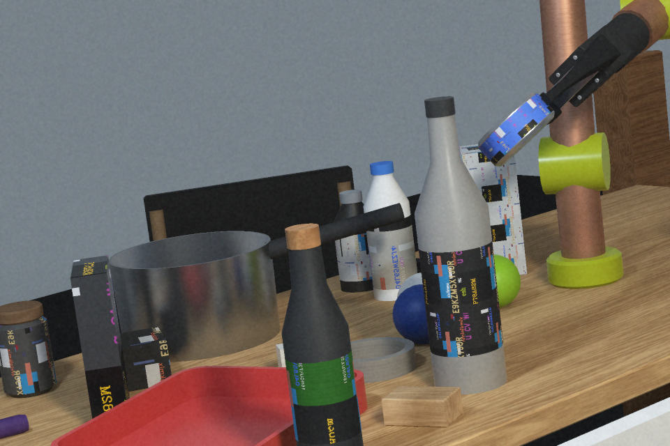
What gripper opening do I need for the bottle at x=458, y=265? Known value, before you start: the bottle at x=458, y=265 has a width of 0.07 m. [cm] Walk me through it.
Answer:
True size ≈ 7.0 cm, as given
Answer: 7.0 cm
